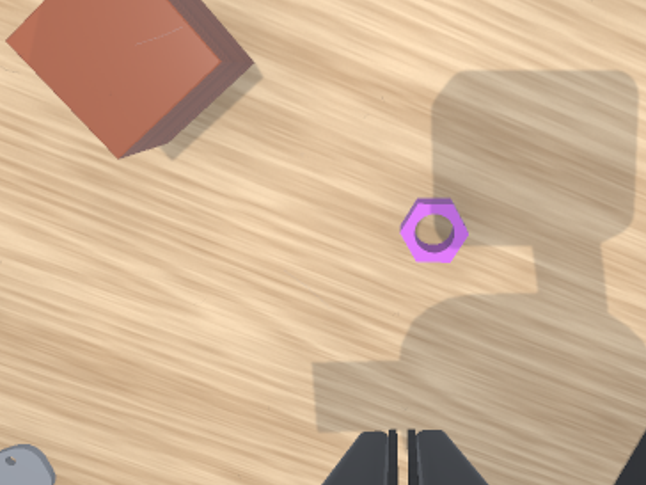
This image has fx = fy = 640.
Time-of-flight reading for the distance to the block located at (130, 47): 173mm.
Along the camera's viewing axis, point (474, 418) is 231mm out.
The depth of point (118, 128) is 179mm.
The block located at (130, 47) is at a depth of 173mm.
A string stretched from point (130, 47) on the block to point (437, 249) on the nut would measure 107mm.
